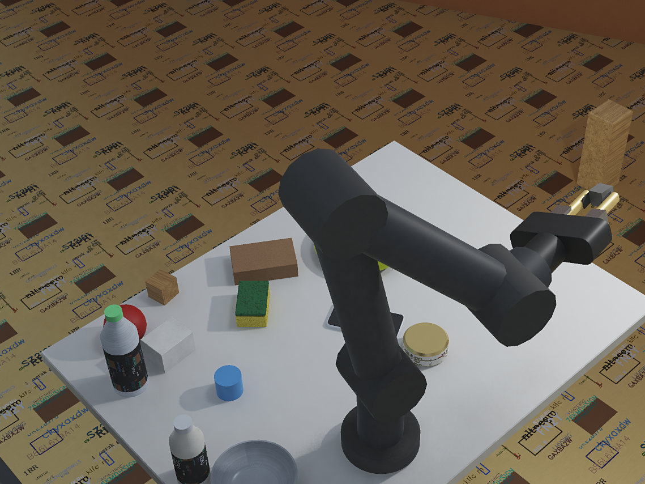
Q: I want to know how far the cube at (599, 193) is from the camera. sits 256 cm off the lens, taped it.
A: The answer is 256 cm.
